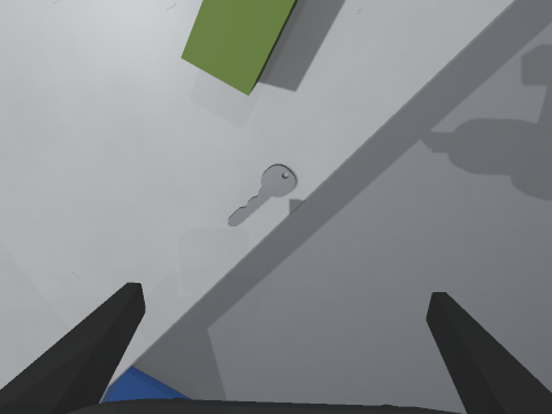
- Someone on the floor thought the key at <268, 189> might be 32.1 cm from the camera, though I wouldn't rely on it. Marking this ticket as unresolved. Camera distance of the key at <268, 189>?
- 20.9 cm
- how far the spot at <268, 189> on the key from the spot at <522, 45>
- 84.3 cm
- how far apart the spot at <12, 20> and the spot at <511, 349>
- 145.2 cm
